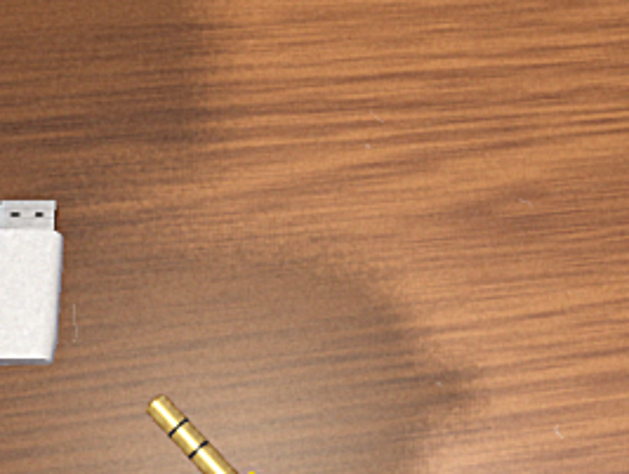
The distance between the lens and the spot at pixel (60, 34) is 26 centimetres.
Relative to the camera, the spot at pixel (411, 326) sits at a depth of 23.4 centimetres.
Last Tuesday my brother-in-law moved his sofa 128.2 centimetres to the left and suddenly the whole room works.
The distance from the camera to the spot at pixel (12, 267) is 22.6 centimetres.
